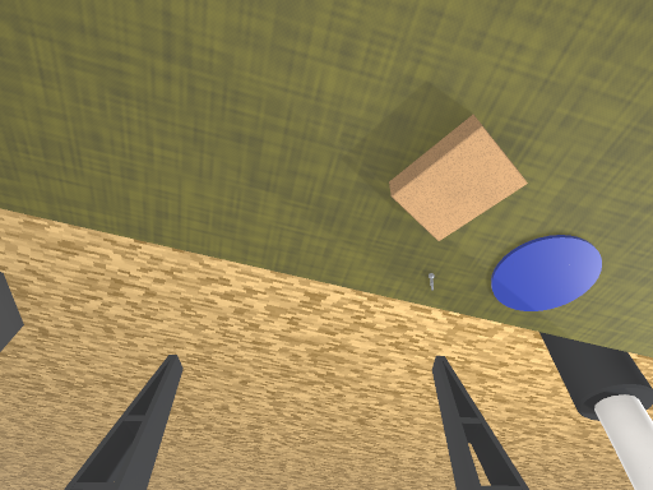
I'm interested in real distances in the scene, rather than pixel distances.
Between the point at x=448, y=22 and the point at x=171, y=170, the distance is 0.242 metres.
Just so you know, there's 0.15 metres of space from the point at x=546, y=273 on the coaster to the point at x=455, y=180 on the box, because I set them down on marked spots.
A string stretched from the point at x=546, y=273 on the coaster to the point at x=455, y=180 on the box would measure 0.15 metres.
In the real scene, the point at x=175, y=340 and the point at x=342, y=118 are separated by 1.518 metres, point to point.
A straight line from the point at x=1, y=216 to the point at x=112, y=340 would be 0.642 metres long.
